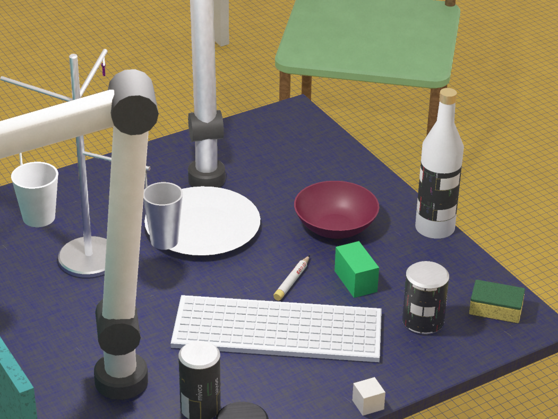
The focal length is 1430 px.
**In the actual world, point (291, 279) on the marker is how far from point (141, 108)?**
0.7 metres

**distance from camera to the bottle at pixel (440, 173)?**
2.6 metres

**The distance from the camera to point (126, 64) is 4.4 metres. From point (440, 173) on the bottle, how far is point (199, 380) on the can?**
0.7 metres

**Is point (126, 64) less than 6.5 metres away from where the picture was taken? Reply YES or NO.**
YES

